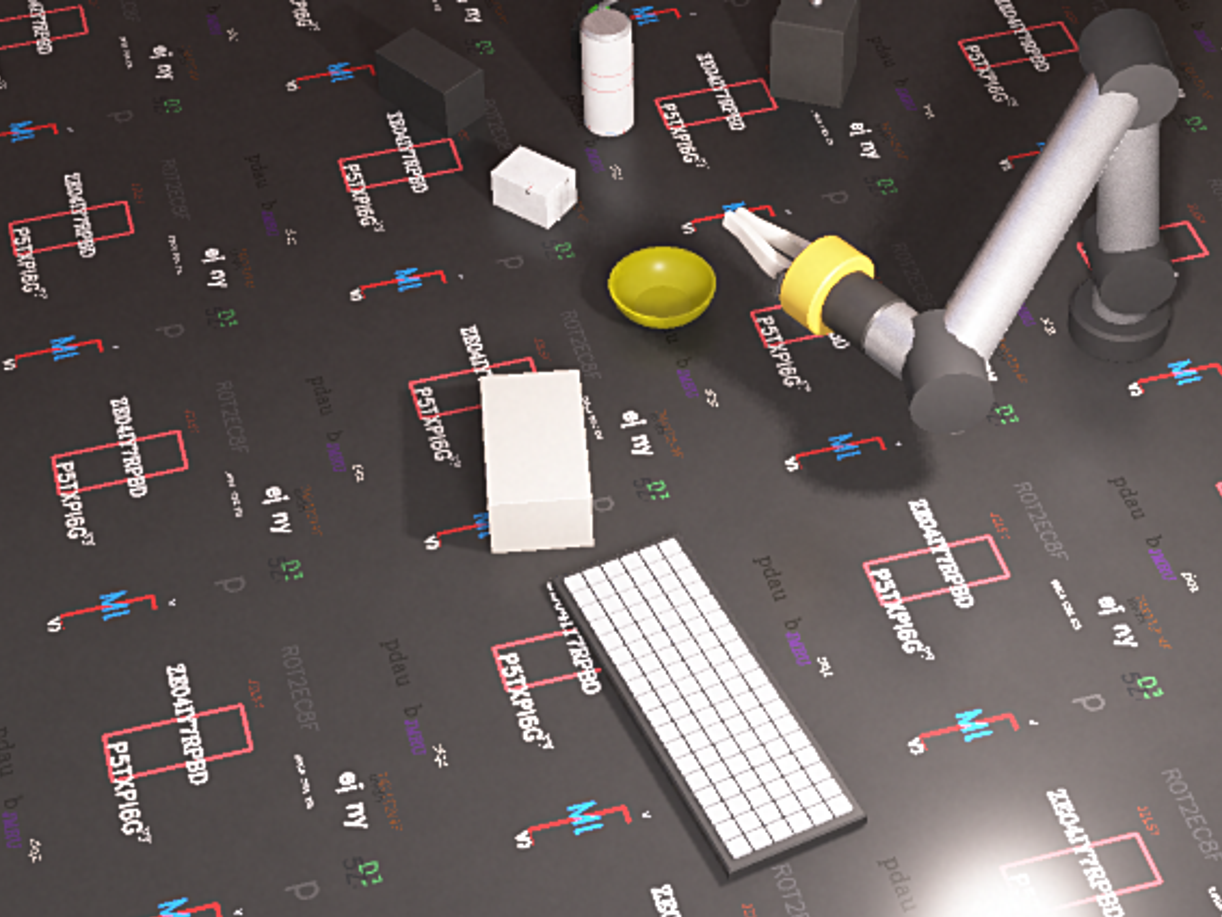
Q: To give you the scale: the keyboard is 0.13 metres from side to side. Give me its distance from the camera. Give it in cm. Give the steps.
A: Physical size = 13.0 cm (as stated)
Opposite edges: (645, 739), (767, 665)
Apparent size = sqrt((767 - 645)**2 + (739 - 665)**2) = 143 px
Focal length ~ 2680 px
Depth = focal length * physical size / apparent size = 2680 * 13.0 / 143 = 243.6 cm
